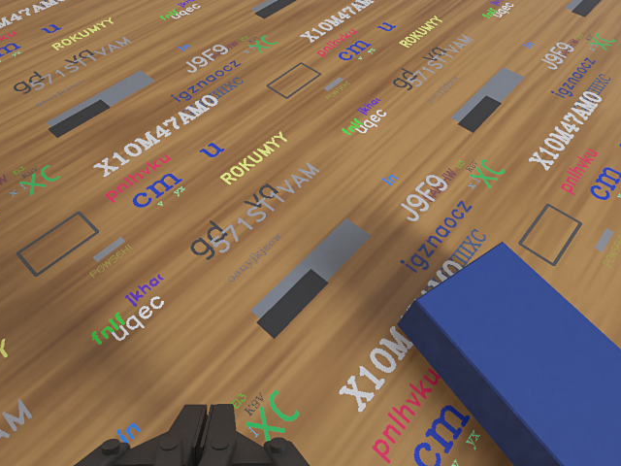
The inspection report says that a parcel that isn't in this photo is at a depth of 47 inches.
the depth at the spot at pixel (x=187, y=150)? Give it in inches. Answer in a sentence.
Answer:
Relative to the camera, the spot at pixel (x=187, y=150) sits at a depth of 8.8 inches.
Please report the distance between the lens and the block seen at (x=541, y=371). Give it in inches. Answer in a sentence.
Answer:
The camera is separated from the block seen at (x=541, y=371) by 5.8 inches.
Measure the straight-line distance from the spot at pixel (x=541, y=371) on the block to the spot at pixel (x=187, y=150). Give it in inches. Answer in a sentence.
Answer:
From the spot at pixel (x=541, y=371) on the block to the spot at pixel (x=187, y=150) it is 7.4 inches.
